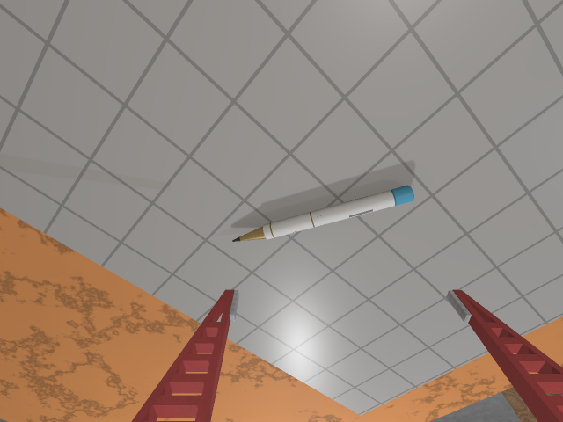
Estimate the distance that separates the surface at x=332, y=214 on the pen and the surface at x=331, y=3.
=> around 11.4 cm
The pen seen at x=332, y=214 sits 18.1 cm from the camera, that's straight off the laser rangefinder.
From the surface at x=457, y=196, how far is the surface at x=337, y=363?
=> around 19.2 cm
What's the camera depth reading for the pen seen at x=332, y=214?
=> 18.1 cm
